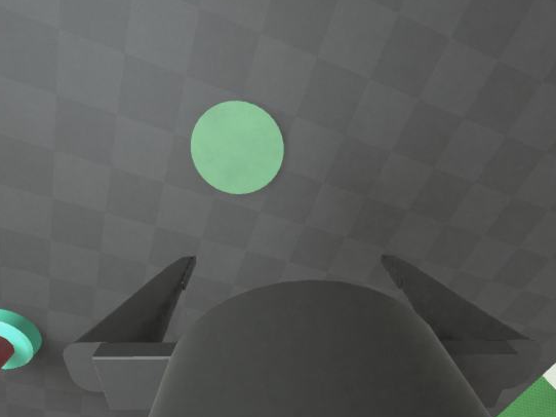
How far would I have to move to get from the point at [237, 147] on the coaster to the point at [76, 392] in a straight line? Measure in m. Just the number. 0.458
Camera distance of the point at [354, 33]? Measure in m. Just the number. 0.264
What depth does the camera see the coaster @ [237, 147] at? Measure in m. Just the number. 0.292
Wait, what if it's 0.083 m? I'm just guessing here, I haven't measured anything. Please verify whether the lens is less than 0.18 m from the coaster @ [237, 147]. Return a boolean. false
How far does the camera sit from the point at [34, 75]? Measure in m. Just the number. 0.256
